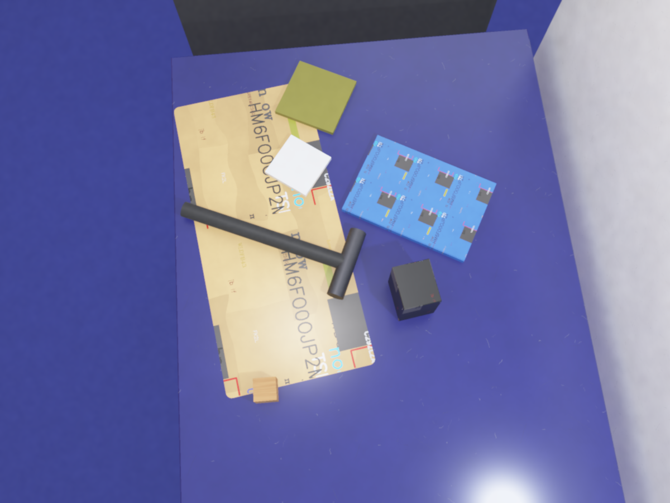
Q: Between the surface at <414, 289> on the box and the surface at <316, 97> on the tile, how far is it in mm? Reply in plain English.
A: Roughly 386mm in a straight line.
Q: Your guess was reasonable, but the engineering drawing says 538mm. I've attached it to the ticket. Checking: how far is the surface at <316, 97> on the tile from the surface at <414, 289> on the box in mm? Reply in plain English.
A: 538mm
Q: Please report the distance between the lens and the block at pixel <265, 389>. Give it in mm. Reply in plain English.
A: That's 1305mm.
